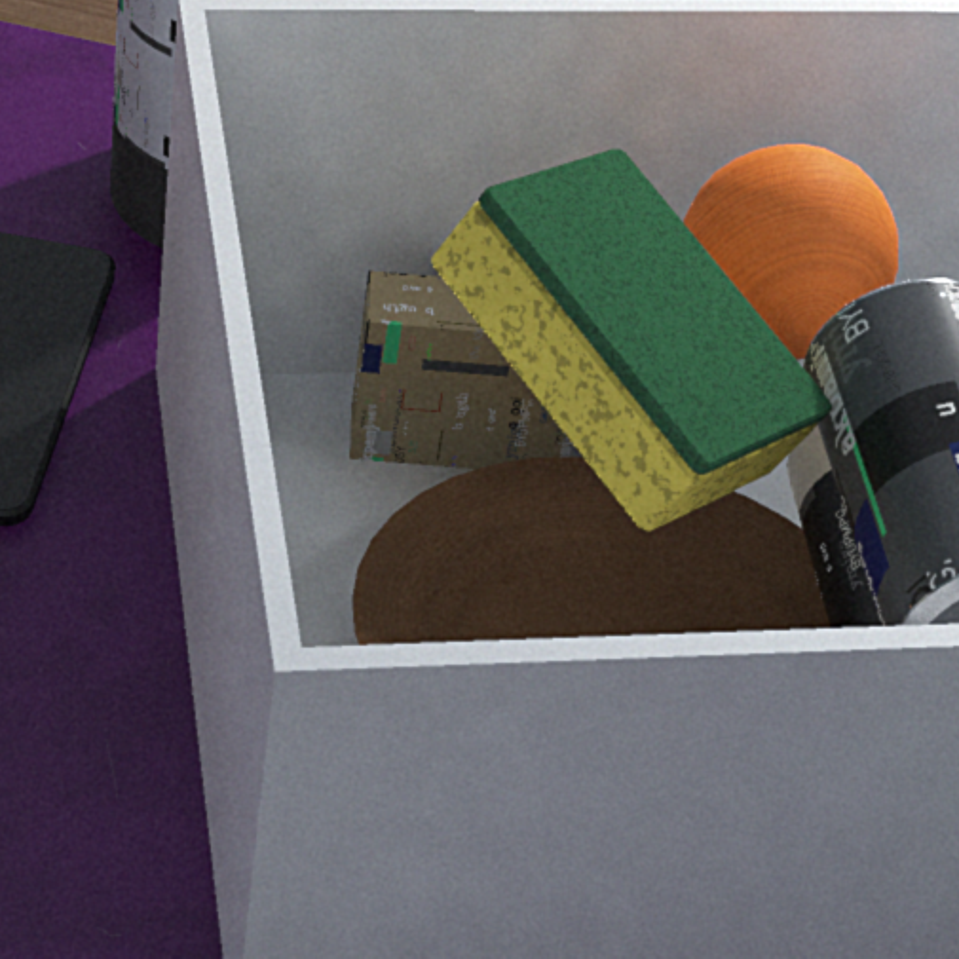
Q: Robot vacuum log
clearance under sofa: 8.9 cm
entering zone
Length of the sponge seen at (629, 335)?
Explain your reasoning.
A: Distance ≈ 85.8 cm
Edges: (508, 181), (749, 482)
Size in pixels = sqrt((749 - 508)^2 + (482 - 181)^2) = 386 px
Focal length ≈ 2840 px
Actual size = distance * size in pixels / focal length = 85.8 * 386 / 2840 = 11.7 cm
